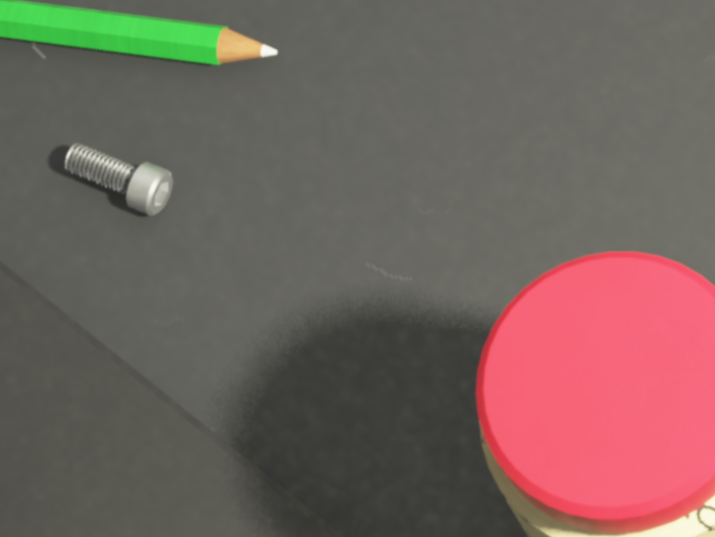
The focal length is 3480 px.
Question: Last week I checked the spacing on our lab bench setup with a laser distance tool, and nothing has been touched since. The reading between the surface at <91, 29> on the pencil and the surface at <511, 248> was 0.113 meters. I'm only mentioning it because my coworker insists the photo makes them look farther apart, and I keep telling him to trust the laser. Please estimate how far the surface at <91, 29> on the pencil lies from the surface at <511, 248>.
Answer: The Euclidean distance from the surface at <91, 29> on the pencil to the surface at <511, 248> measures 0.113 meters.

